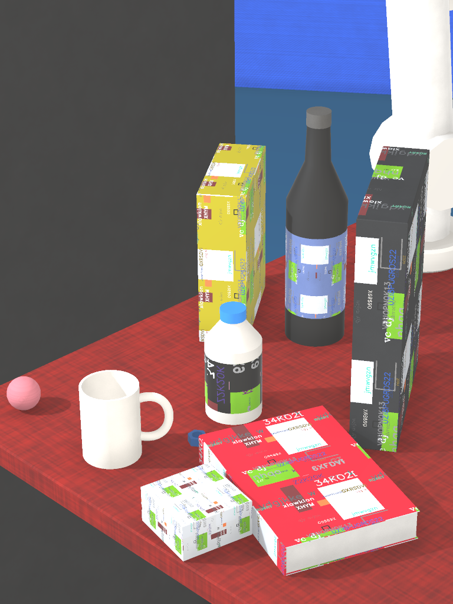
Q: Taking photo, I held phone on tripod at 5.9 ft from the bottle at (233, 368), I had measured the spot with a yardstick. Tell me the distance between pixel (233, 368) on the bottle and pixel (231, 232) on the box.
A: 0.7 ft
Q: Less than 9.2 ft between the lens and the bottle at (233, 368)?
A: Yes
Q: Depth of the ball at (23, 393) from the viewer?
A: The depth is 6 ft.
